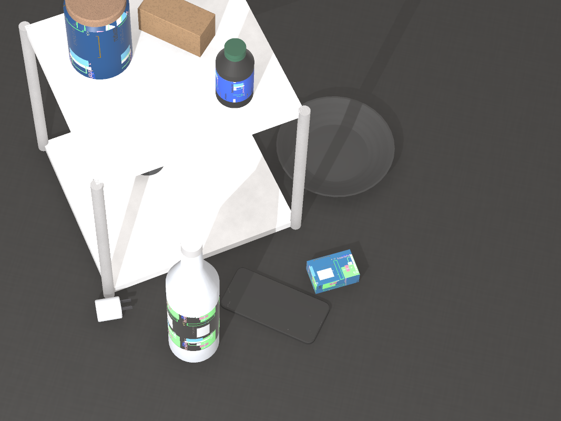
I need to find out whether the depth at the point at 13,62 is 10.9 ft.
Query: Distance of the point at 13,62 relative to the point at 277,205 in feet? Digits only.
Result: 1.7
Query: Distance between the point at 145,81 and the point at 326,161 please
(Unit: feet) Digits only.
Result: 1.4
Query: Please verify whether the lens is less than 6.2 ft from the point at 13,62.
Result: No
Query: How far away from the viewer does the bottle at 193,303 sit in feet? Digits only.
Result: 8.1
